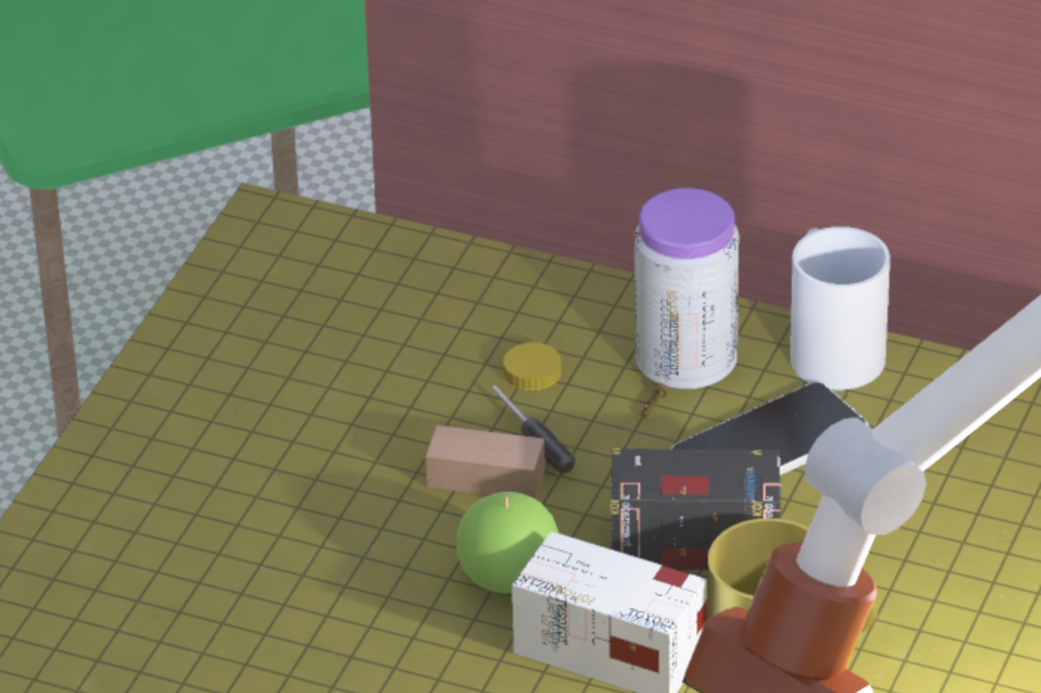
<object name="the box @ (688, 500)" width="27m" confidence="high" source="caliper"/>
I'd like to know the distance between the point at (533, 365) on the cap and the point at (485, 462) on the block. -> 0.15m
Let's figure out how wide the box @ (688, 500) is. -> I think there's been a mix-up: it looks like 0.13m, not 27m.
